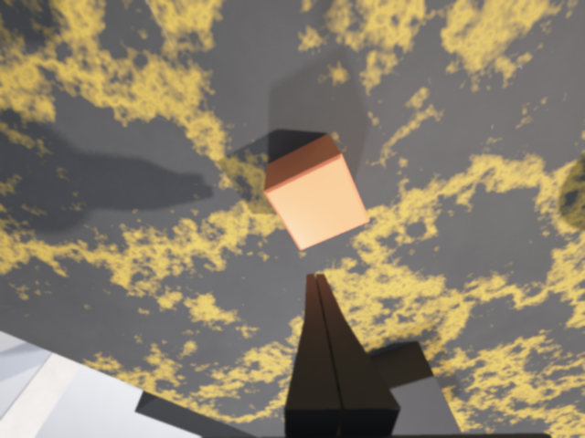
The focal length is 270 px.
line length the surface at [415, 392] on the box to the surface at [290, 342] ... 12.2 cm.
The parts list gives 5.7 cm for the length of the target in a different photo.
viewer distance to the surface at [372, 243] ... 20 cm.
